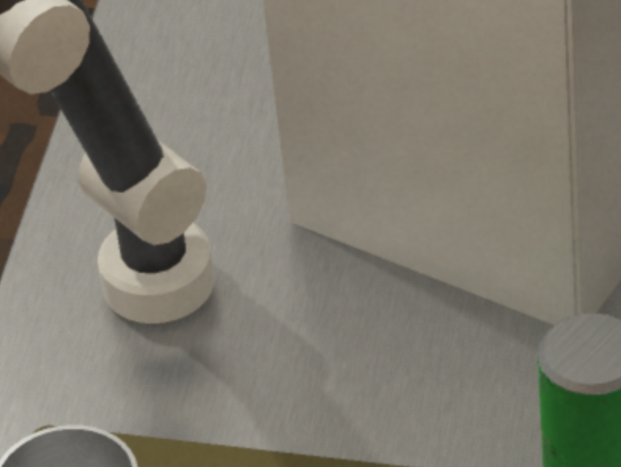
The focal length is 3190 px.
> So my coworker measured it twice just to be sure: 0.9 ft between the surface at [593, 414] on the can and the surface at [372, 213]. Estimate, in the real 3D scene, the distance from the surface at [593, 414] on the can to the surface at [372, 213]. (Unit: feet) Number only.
0.9
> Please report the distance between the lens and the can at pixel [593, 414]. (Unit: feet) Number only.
6
